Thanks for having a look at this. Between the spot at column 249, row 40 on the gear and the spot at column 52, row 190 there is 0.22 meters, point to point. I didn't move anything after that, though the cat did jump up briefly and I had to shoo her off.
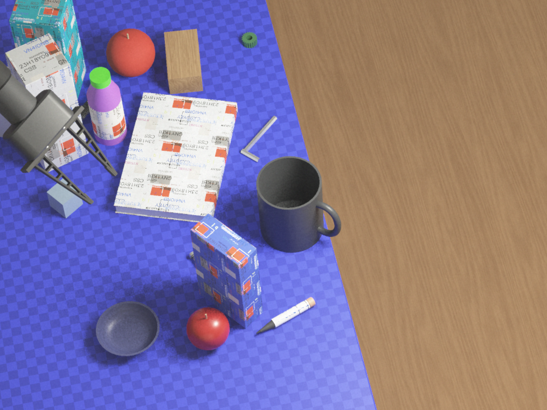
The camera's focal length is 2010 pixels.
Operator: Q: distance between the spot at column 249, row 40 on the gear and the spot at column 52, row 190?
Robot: 0.22 meters
